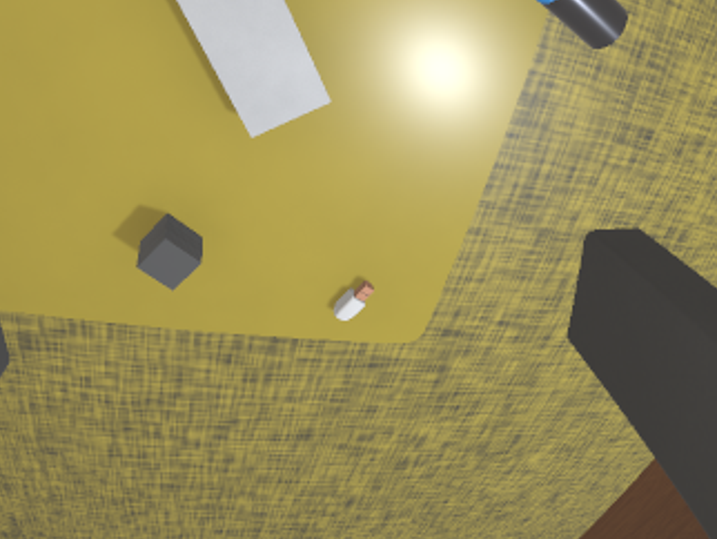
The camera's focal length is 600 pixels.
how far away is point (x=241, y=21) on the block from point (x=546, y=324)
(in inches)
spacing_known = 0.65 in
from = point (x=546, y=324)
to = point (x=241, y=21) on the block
Roughly 13.9 in. The 0.65 in figure must have the wrong number or unit.
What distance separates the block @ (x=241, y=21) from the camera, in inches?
~10.7 in.
